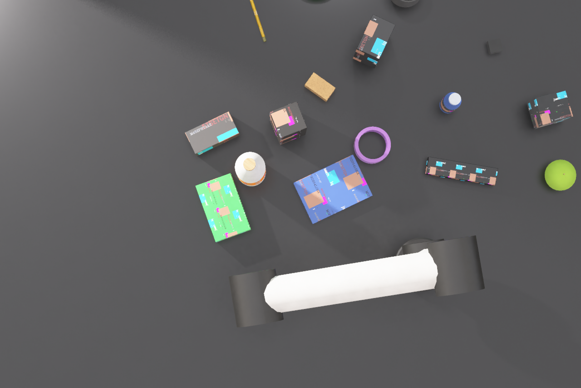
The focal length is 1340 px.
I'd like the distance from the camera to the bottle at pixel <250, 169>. The z-distance from the camera to the bottle at pixel <250, 169> is 3.23 m.
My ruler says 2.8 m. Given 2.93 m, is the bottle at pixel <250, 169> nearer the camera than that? yes
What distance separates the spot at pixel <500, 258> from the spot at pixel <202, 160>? Taking depth into account, the spot at pixel <500, 258> and the spot at pixel <202, 160> are 0.72 m apart.
